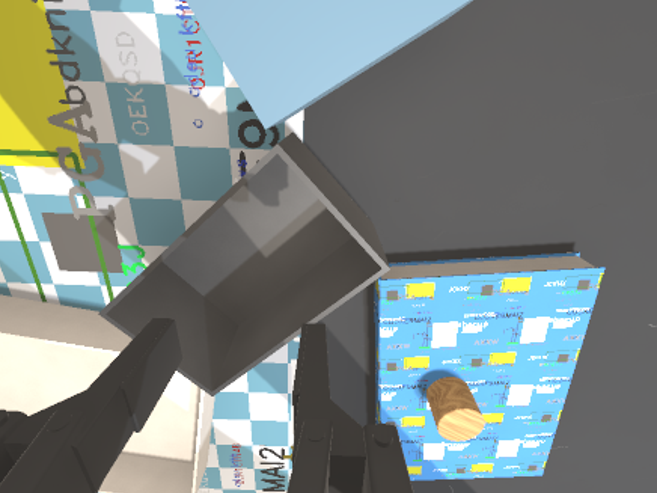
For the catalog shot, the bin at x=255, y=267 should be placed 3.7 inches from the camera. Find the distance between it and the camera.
around 8 inches

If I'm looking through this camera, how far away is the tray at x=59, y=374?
around 9.5 inches

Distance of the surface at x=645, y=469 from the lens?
around 11.7 inches

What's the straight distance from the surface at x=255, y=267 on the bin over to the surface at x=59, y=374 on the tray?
around 7.2 inches

